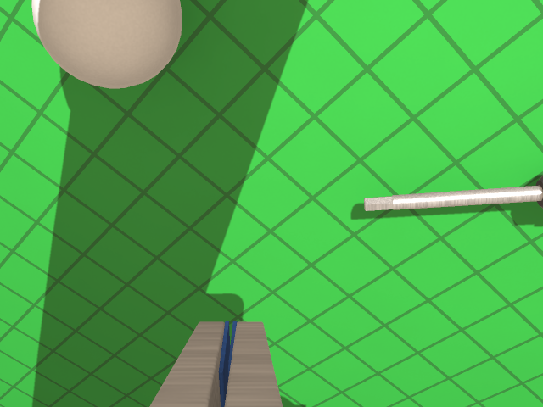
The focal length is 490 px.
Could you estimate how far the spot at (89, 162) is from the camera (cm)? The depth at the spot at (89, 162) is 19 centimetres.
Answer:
19 centimetres
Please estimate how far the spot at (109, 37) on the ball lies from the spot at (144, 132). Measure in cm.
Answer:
6 centimetres
